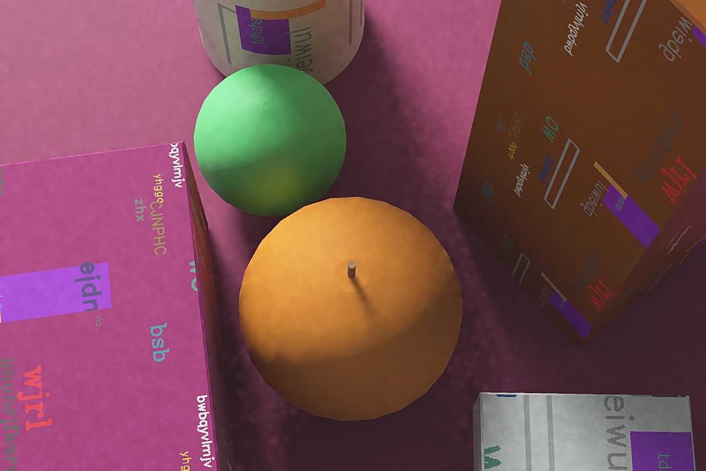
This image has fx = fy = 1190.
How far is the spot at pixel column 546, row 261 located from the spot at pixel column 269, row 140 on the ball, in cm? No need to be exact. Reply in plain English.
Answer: About 11 cm, straight-line.
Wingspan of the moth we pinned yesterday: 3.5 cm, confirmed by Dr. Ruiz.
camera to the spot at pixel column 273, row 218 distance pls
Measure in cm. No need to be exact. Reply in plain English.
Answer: I'd estimate 46 cm.
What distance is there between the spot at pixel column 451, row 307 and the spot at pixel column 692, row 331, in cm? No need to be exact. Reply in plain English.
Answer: roughly 11 cm
